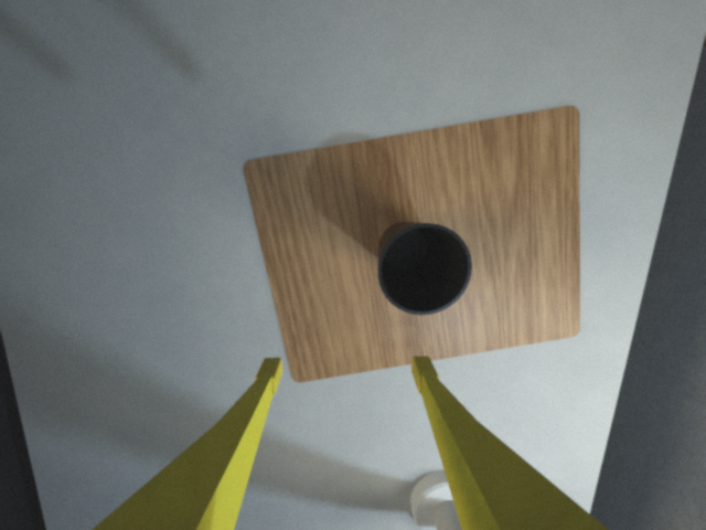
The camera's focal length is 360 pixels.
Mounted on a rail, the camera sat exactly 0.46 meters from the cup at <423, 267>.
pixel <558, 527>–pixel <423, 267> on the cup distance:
0.37 meters.
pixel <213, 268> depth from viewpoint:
0.47 meters.
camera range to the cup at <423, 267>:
0.46 meters.
